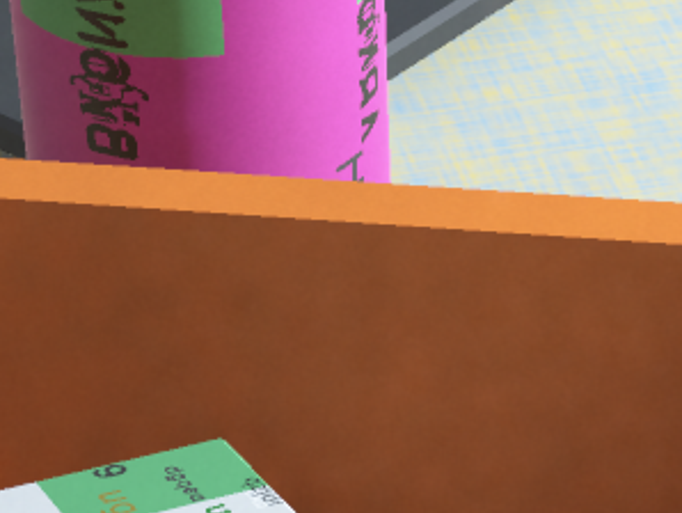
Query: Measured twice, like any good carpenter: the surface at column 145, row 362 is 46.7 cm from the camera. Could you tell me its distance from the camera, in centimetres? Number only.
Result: 46.7
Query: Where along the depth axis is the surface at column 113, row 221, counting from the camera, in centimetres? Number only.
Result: 45.4
